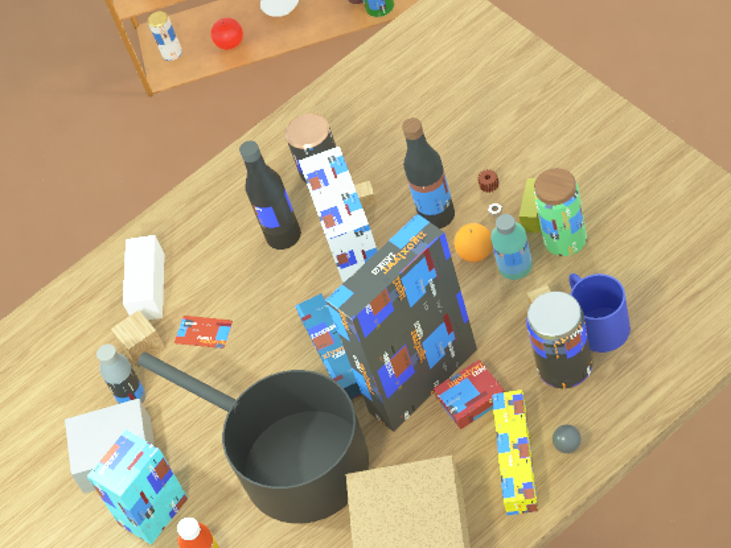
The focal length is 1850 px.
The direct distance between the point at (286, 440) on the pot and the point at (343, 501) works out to 0.15 m.
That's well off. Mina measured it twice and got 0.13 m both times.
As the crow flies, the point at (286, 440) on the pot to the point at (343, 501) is 0.13 m.
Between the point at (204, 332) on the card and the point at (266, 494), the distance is 0.33 m.
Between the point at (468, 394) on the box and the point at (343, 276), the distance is 0.23 m.
